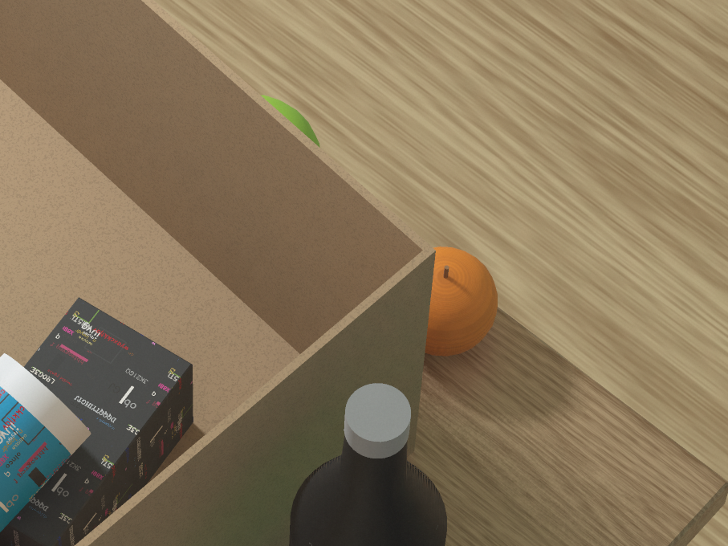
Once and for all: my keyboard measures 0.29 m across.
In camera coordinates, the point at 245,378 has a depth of 1.96 m.
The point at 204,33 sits 3.18 m from the camera.
